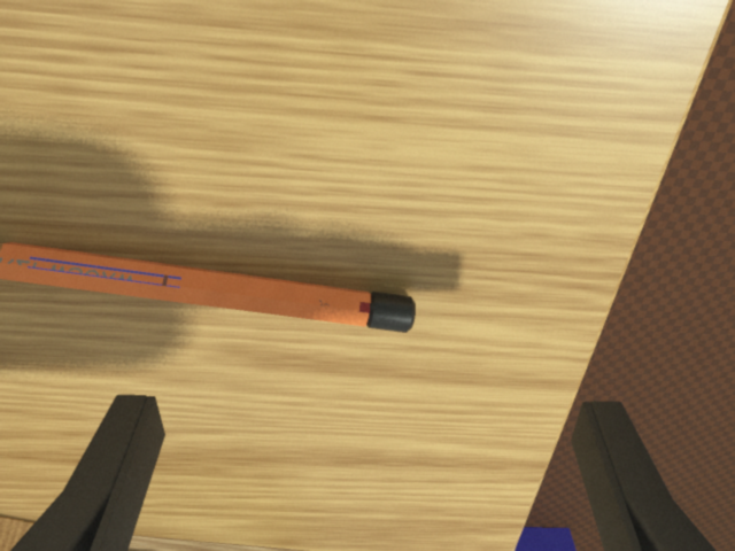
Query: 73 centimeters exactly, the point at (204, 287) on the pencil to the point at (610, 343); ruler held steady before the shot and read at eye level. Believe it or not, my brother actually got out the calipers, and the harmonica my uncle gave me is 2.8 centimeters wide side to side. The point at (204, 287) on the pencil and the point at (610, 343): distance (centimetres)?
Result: 73
